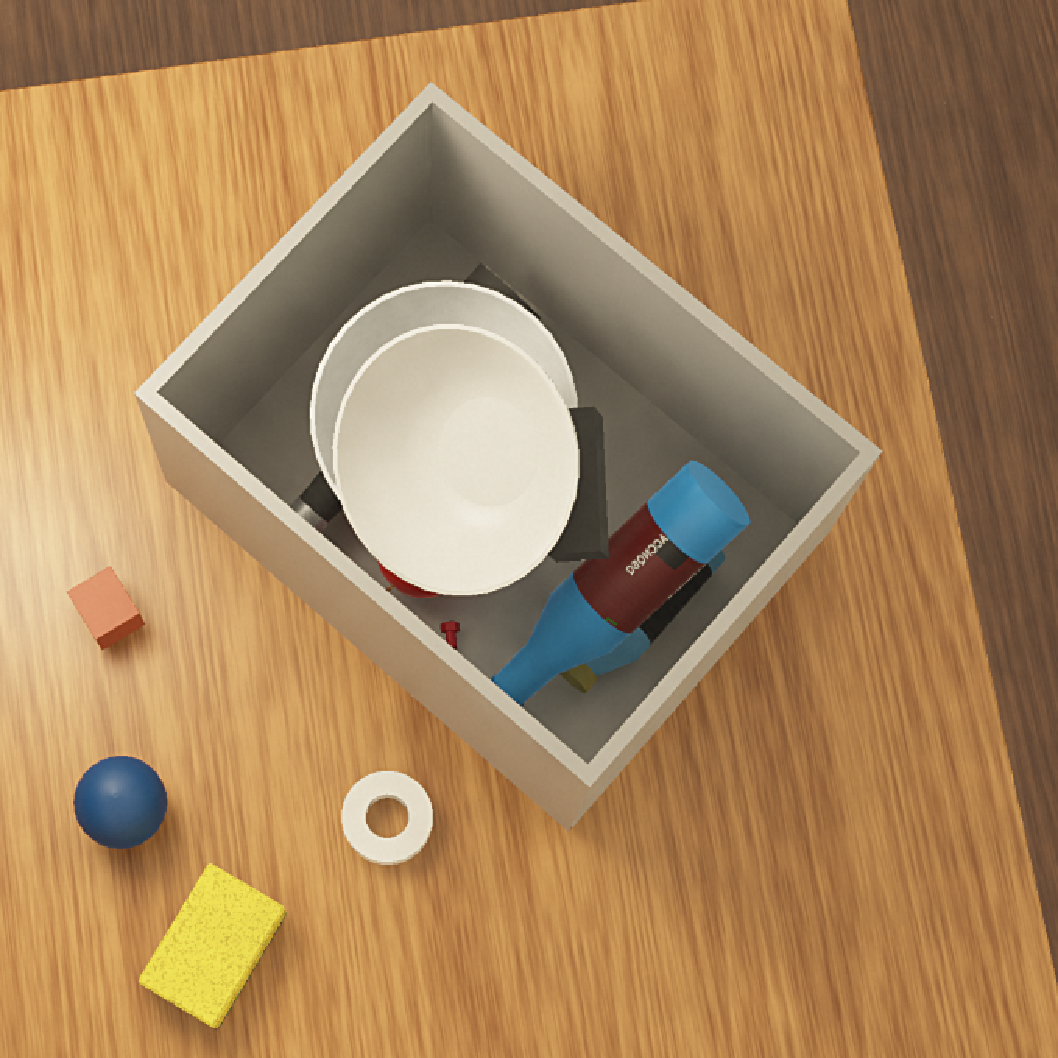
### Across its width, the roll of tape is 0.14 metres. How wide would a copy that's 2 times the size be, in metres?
It works out to 0.28 metres.

